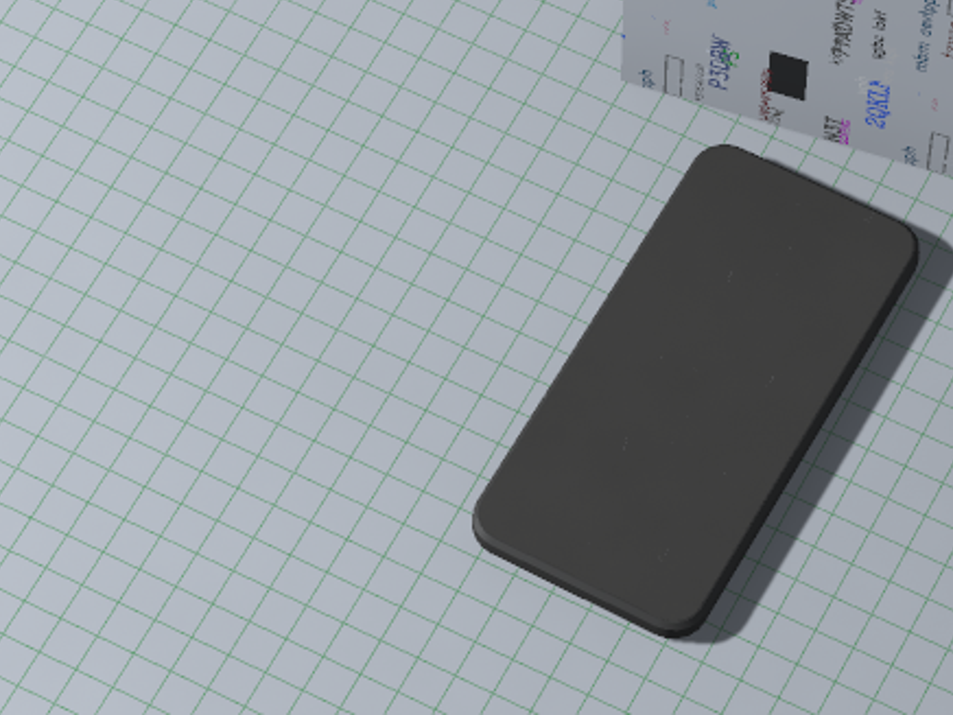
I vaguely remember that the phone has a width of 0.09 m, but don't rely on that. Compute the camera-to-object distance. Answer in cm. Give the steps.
Real span ~ 7.2 cm
Endpoints: (590, 324), (806, 453)
Apparent span = sqrt((806 - 590)**2 + (453 - 324)**2) = 252 px
Focal length ~ 4910 px
Distance = focal length * real span / apparent span = 4910 * 7.2 / 252 = 140.3 cm
